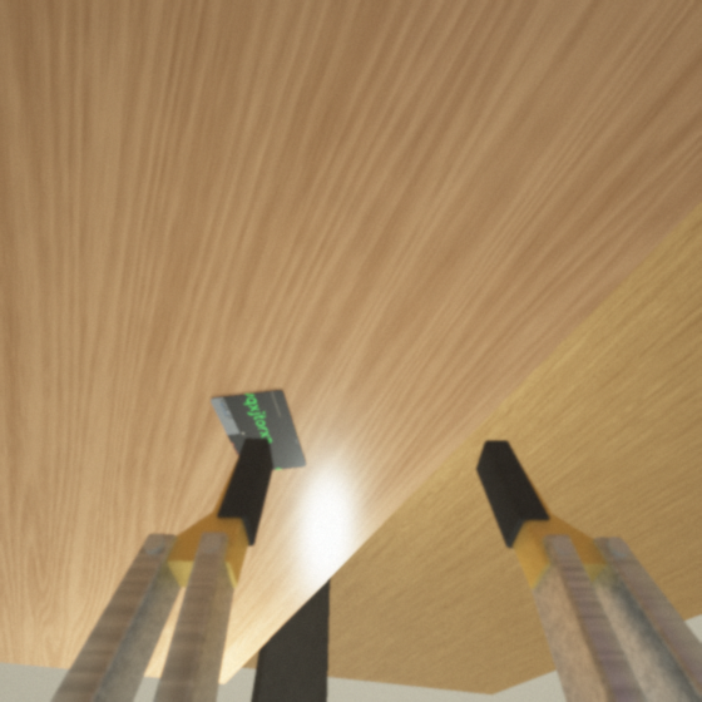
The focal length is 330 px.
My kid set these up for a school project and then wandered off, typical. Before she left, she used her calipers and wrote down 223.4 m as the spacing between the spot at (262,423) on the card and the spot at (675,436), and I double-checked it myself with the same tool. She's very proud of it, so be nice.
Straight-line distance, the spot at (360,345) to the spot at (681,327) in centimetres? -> roughly 169.5 centimetres
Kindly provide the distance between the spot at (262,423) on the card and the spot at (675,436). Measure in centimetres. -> 223.4 m can't be right. It looks like about 223.4 centimetres.
